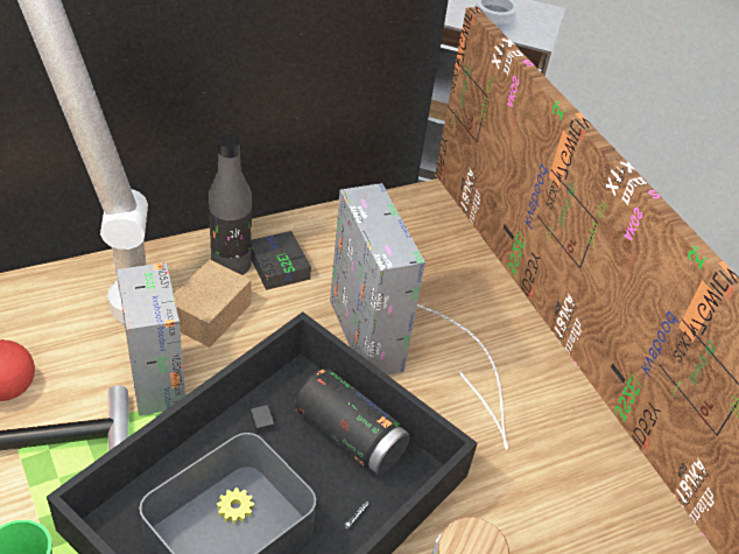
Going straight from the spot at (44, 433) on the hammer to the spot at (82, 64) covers 445 mm.
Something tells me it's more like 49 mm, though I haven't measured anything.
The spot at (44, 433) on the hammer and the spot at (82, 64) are 445 mm apart.
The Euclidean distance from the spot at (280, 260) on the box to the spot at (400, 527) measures 481 mm.
